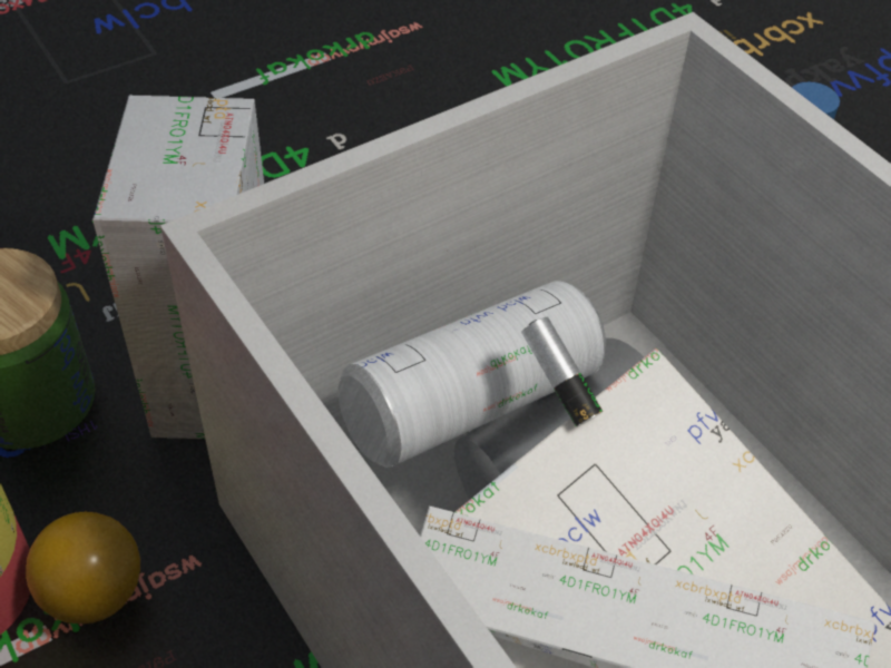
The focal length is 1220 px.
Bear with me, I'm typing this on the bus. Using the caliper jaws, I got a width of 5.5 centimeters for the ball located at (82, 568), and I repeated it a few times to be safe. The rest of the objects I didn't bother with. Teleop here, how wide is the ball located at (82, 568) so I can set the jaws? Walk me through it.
Actual size ≈ 5.5 cm (given)
Answer: 5.5 cm
